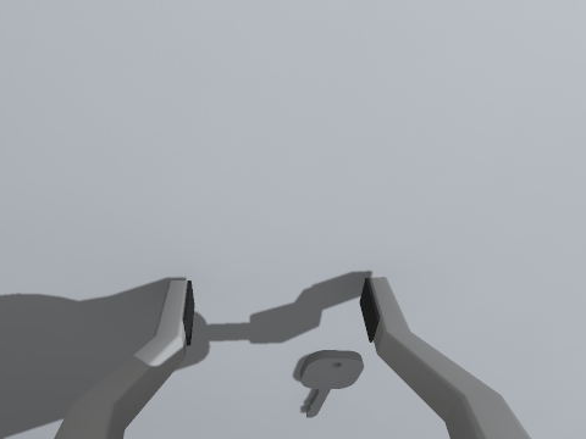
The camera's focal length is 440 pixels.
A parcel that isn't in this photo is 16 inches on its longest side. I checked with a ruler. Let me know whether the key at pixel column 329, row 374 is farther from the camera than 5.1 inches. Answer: Yep
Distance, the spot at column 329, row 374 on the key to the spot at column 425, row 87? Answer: About 5 inches
